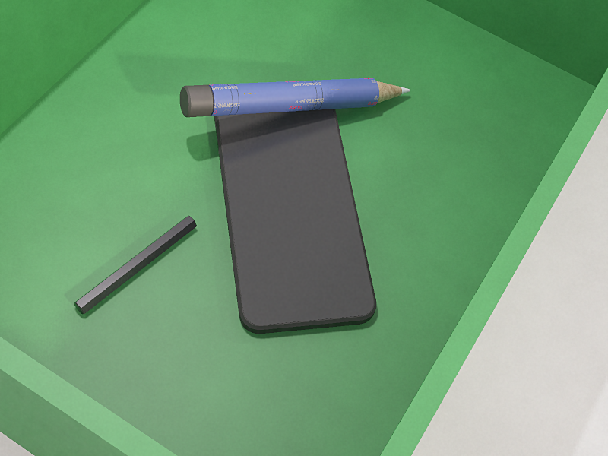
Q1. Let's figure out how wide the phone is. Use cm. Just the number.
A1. 7.4

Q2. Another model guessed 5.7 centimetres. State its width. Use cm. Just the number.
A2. 7.4

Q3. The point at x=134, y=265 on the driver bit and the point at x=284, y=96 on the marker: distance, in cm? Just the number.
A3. 13.1

